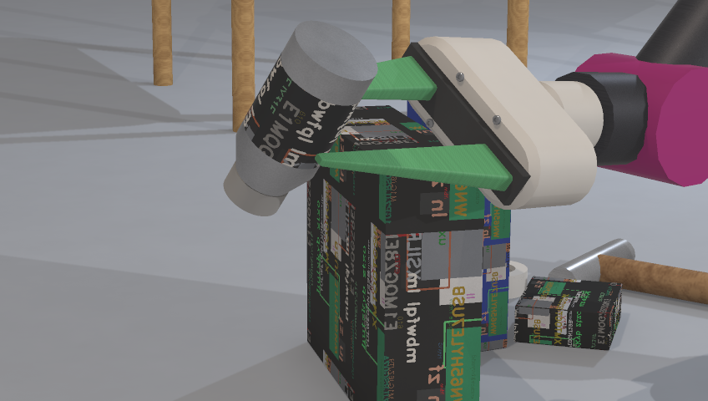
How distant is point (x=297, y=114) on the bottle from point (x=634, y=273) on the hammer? 60.6 cm
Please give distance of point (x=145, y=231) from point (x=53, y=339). 31.4 cm
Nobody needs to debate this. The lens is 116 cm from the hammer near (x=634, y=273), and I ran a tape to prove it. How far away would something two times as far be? 232 cm
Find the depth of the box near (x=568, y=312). 104.1 cm
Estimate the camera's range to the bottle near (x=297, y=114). 65.6 cm
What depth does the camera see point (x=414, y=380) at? 87 cm
